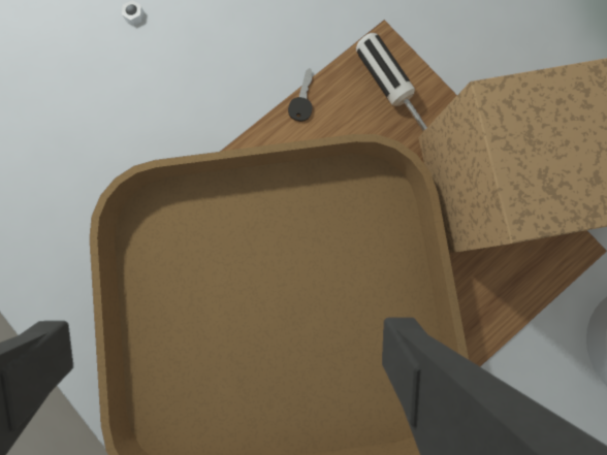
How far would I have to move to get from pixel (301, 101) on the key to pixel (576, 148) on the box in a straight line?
195 mm.
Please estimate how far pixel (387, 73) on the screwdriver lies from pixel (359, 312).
191 mm.
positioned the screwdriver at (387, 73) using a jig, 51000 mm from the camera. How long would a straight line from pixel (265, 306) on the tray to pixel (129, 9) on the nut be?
285 mm.
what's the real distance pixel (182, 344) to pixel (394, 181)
215 mm.
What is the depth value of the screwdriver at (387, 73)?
Roughly 315 mm. The 51000 mm figure must have the wrong number or unit.
